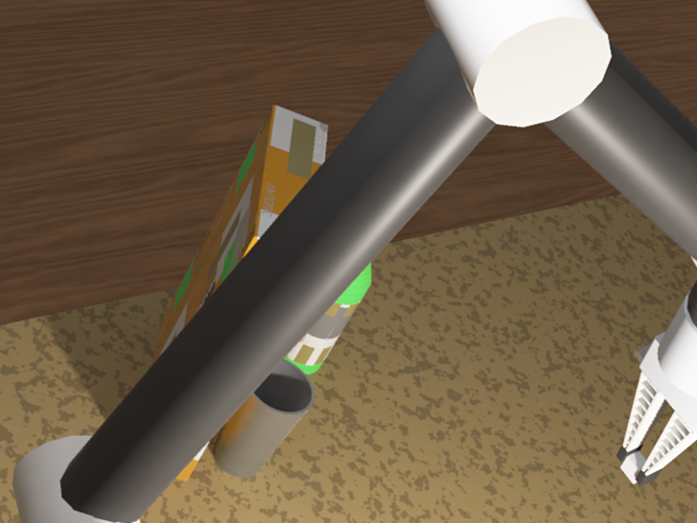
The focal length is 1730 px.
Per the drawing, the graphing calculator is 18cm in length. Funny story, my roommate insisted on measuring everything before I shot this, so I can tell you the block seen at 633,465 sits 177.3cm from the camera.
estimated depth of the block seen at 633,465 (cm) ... 177.3
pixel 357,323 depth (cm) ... 221.6
